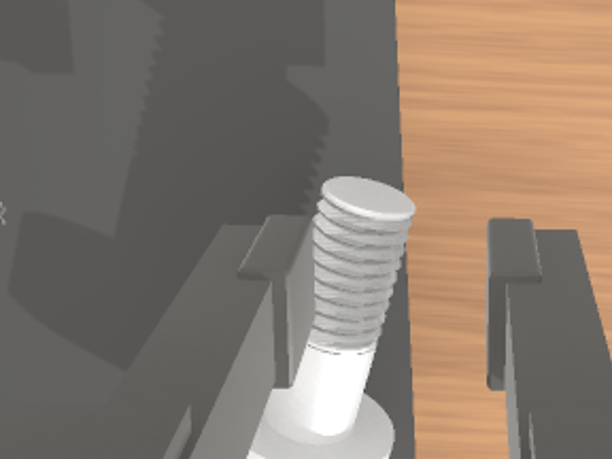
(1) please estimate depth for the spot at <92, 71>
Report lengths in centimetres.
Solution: Approx. 18.7 centimeters
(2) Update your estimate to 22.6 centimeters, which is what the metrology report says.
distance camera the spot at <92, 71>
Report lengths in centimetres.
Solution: 22.6 centimeters
